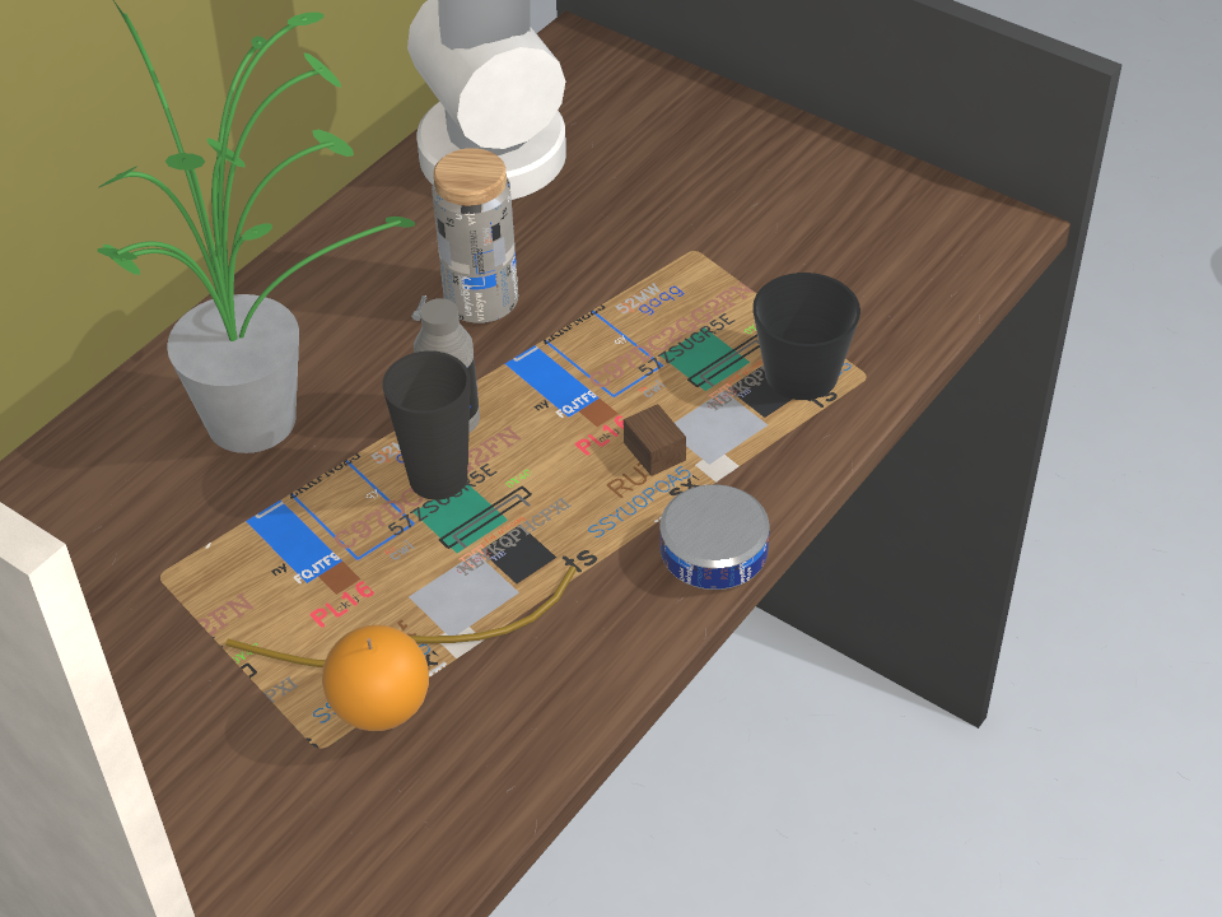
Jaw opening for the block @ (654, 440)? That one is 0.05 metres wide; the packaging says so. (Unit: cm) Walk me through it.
True span: about 5.0 cm (your figure)
No estimate is needed, so the answer is 5.0 cm.
